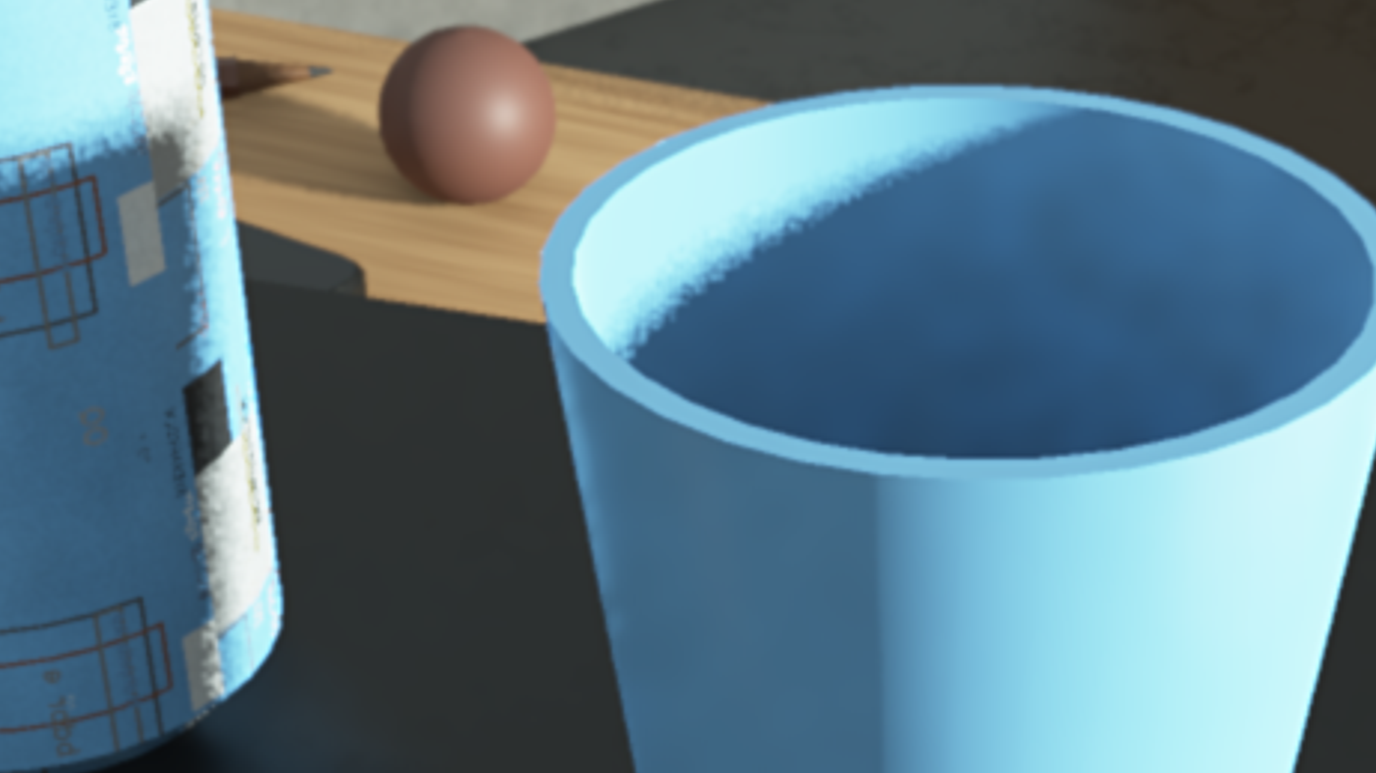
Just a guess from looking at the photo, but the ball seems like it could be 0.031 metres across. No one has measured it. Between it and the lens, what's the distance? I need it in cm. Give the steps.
Physical span ≈ 3.8 cm
Edges: (380, 114), (553, 114)
Span in pixels = 553 - 380 = 173 px
Focal length ≈ 3020 px
Depth = focal length · physical span / span in pixels = 3020 · 3.8 / 173 = 66.3 cm
